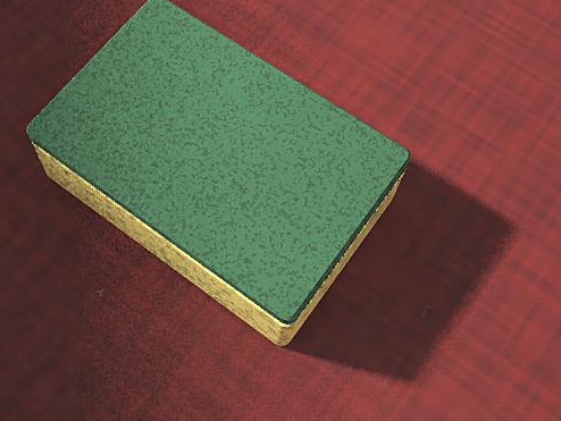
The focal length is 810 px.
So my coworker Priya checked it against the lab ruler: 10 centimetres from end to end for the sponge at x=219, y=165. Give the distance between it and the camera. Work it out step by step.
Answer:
Actual size = 10.0 cm (given)
Edge pixels: (87, 63), (352, 254)
Size in pixels = sqrt((352 - 87)^2 + (254 - 63)^2) = 327 px
Depth = focal length * actual size / size in pixels = 810 * 10.0 / 327 = 24.8 cm
